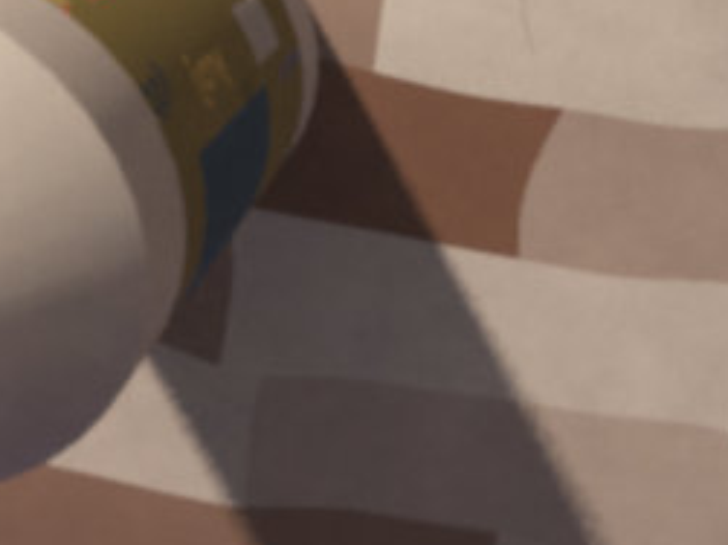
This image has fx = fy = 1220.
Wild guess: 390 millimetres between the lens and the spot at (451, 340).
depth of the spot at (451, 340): 263 millimetres.
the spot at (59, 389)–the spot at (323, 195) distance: 116 millimetres.
